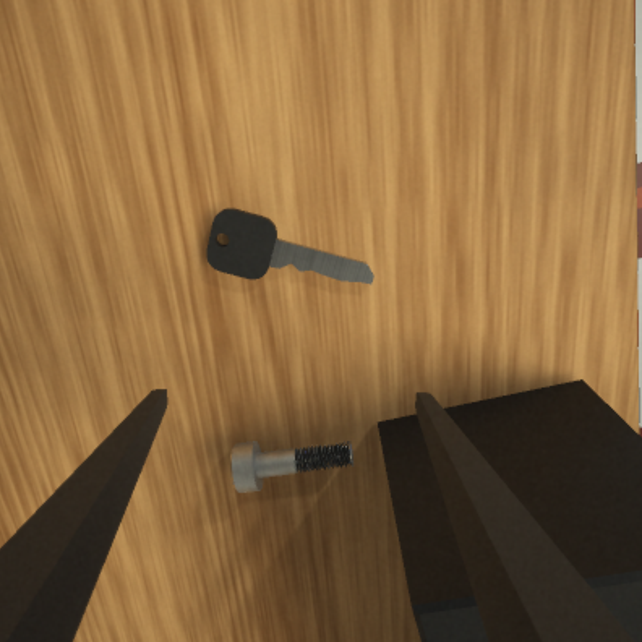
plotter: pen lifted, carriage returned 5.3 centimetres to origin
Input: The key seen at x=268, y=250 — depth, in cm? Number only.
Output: 13.7
